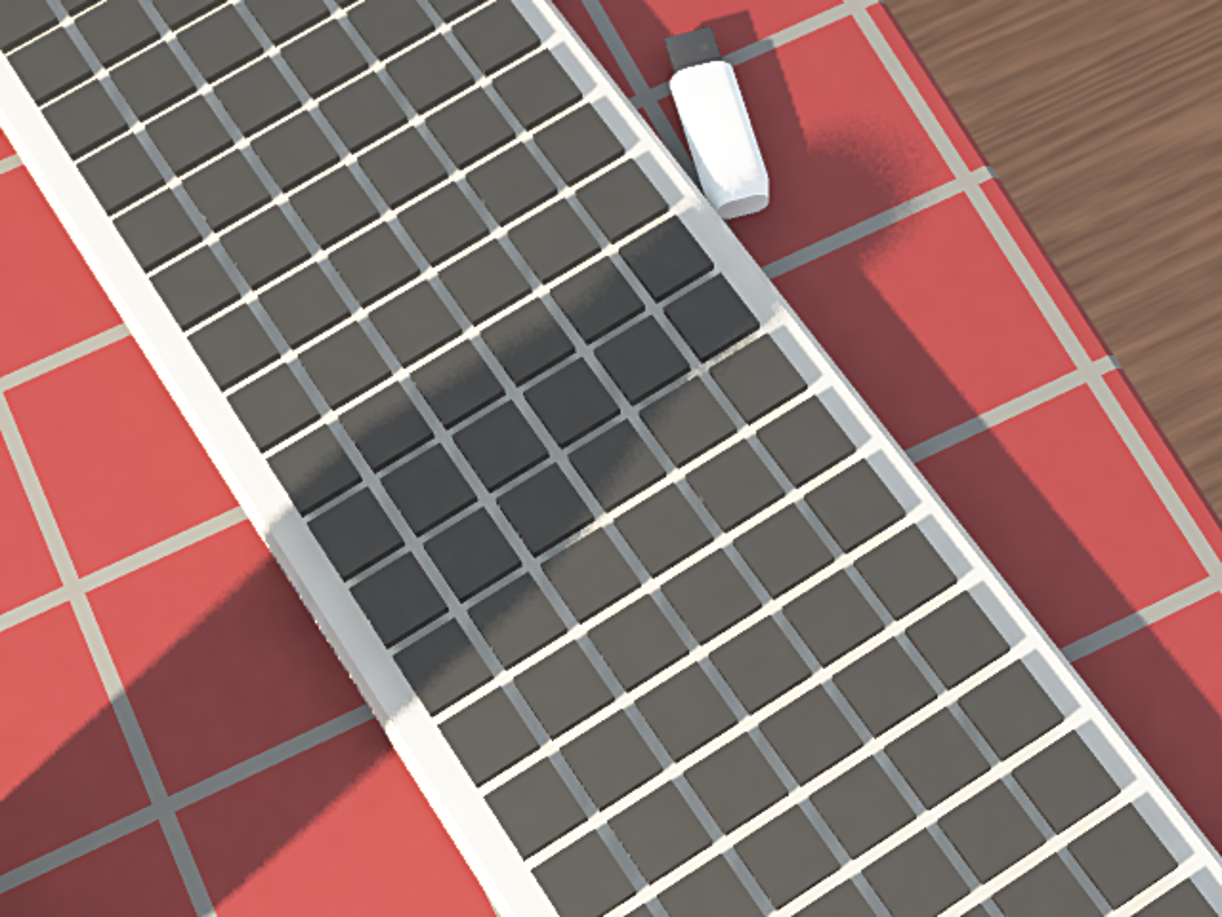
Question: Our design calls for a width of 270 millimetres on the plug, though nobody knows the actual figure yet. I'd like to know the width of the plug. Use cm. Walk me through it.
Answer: Depth ≈ 59.0 cm
Edge pixels: (686, 133), (746, 113)
Size in pixels = √((746 - 686)² + (133 - 113)²) = 63 px
Focal length ≈ 2450 px
Physical size = depth · size in pixels / focal length = 59.0 · 63 / 2450 = 1.5 cm
